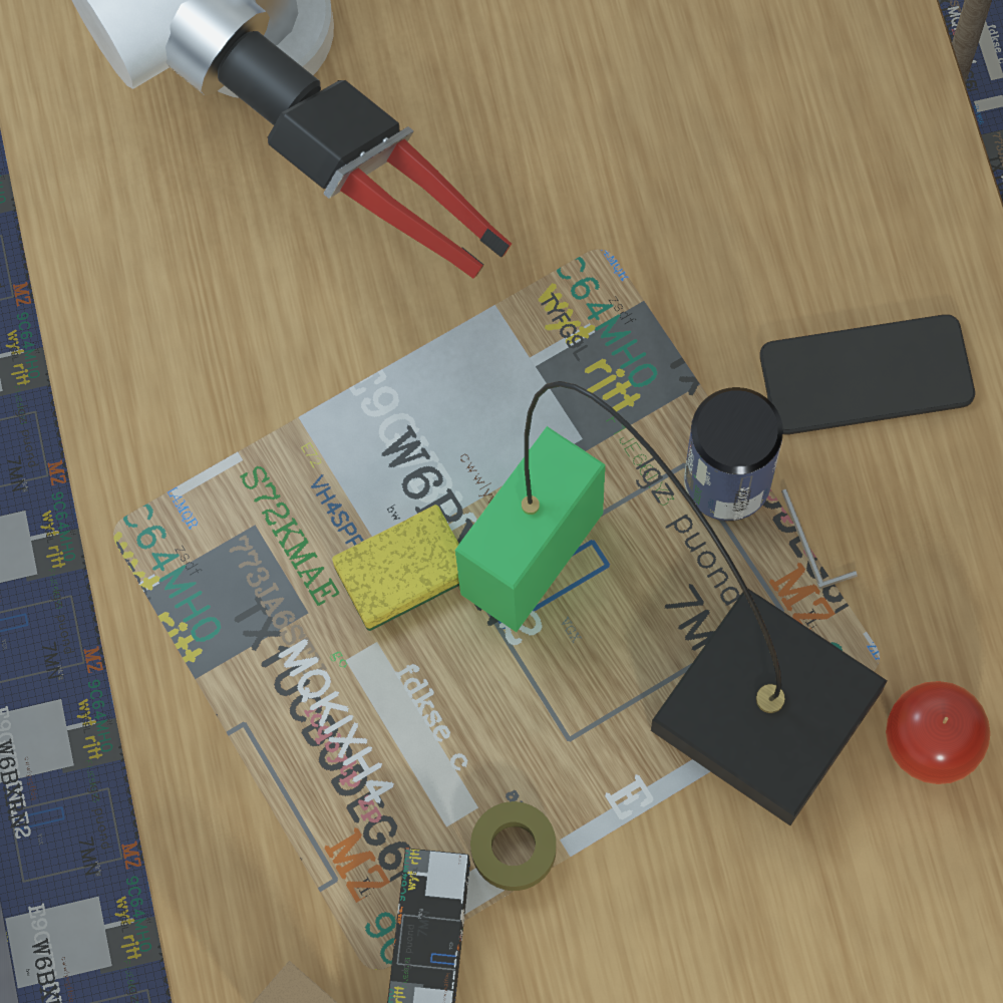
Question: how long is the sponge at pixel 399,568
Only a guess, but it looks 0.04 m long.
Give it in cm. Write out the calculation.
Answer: Distance from the camera ≈ 199.5 cm
Edge pixels: (349, 594), (457, 539)
Size in pixels = √((457 − 349)² + (594 − 539)²) = 121 px
Focal length ≈ 2680 px
True size = distance from the camera × size in pixels ÷ focal length = 199.5 × 121 ÷ 2680 = 9.0 cm
